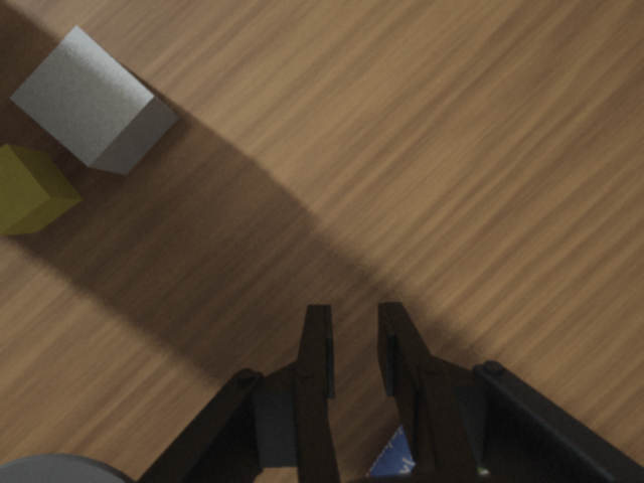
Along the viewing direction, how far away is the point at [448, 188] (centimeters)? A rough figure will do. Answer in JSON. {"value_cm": 19}
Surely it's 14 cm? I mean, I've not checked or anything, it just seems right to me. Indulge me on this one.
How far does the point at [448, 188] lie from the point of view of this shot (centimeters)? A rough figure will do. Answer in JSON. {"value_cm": 19}
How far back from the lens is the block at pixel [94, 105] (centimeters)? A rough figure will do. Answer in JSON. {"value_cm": 14}
